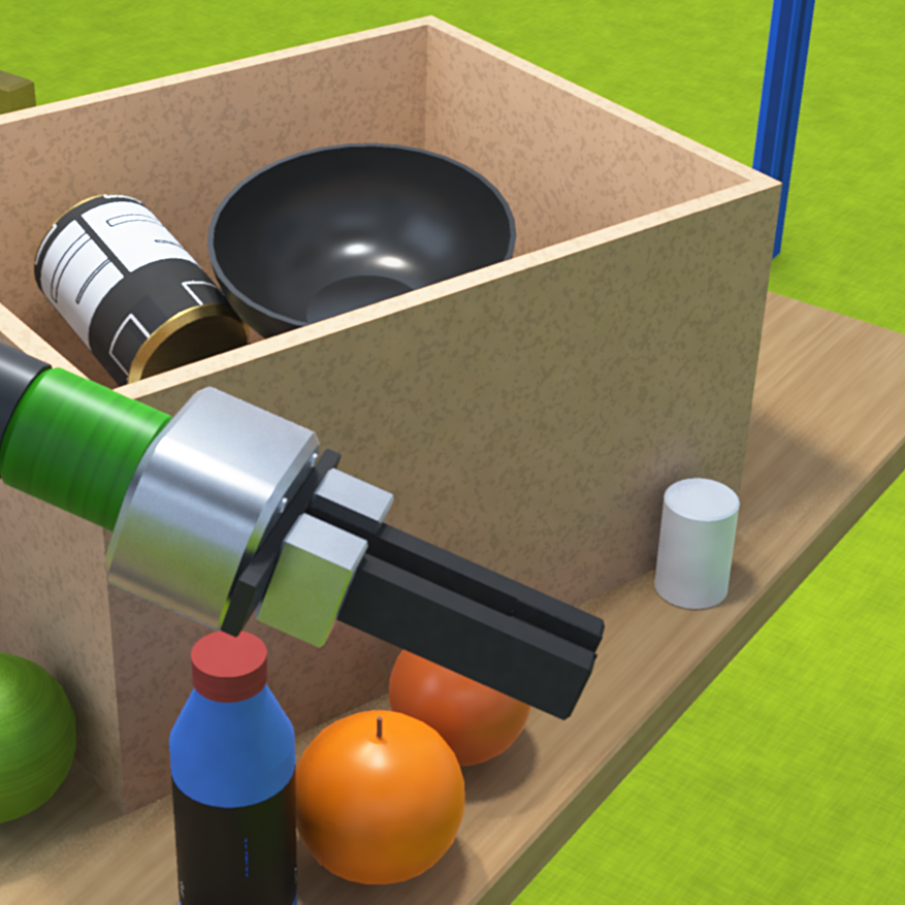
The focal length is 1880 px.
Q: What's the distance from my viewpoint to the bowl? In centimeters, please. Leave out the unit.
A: 105.8
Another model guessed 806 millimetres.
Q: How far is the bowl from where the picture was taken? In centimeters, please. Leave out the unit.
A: 105.8
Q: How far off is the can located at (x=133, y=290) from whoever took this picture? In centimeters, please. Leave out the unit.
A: 97.5
